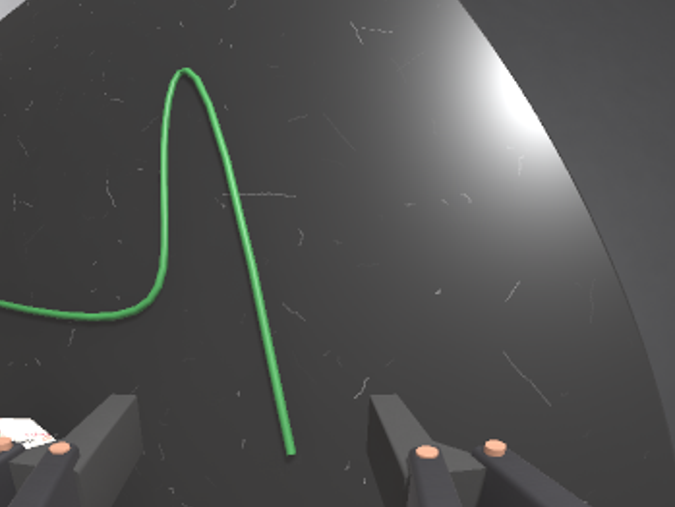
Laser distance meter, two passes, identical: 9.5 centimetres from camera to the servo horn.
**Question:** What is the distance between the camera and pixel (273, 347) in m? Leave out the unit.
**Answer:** 0.194

